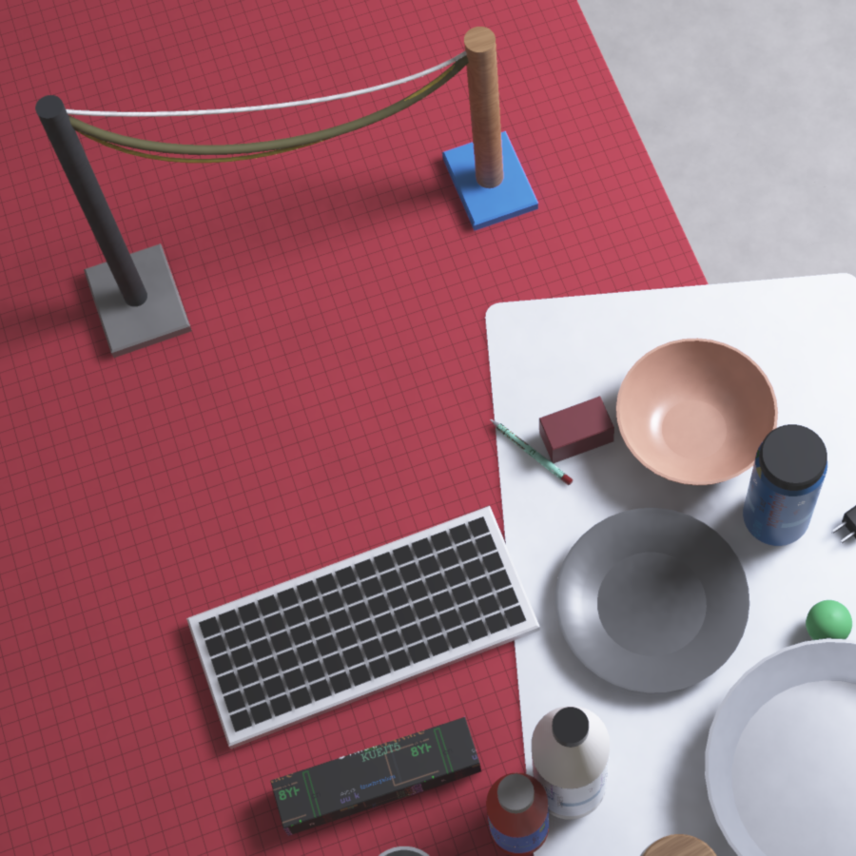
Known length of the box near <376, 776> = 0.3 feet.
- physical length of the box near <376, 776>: 0.3 feet
